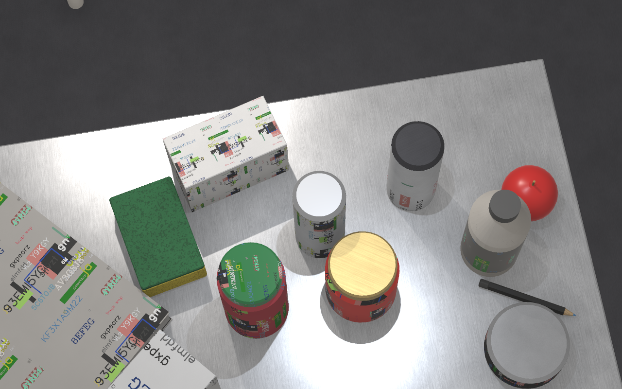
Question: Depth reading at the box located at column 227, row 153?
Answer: About 1.47 m.

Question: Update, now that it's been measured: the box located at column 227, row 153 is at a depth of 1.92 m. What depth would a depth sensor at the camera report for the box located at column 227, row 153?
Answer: 1.92 m.

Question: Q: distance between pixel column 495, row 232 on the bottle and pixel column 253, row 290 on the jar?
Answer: About 0.32 m.

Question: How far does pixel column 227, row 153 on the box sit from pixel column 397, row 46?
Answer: About 1.47 m.

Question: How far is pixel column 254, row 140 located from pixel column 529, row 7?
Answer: About 1.6 m.

